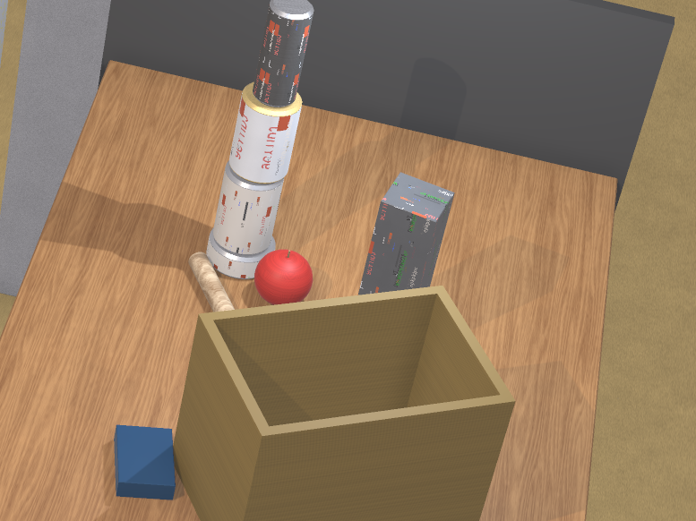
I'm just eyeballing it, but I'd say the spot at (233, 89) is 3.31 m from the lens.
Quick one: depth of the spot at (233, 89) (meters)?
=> 3.54
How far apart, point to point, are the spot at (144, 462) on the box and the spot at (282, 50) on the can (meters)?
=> 0.52
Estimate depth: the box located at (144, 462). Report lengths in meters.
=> 2.88
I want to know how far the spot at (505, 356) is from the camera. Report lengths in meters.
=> 3.19
